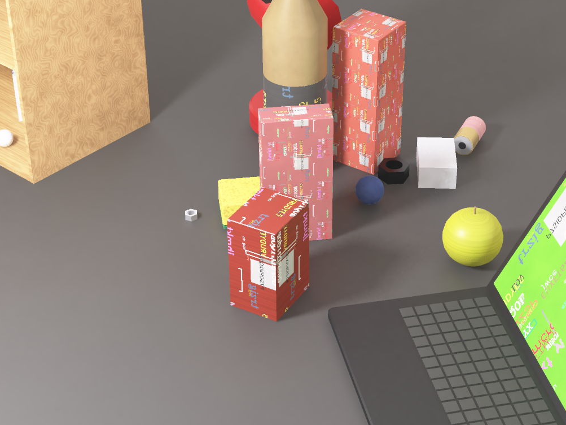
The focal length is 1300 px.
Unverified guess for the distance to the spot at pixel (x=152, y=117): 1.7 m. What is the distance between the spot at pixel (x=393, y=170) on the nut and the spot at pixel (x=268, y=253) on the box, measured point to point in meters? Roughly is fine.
about 0.4 m
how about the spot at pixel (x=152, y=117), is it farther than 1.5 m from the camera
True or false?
true
